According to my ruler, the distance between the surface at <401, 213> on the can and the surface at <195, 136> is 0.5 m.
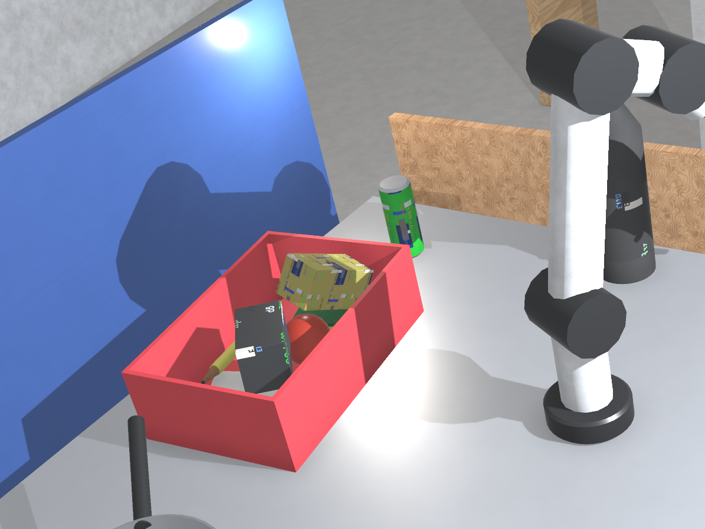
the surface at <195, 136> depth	2.7 m
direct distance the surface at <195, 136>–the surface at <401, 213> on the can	0.5 m
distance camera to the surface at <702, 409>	2.1 m
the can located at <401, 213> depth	2.6 m
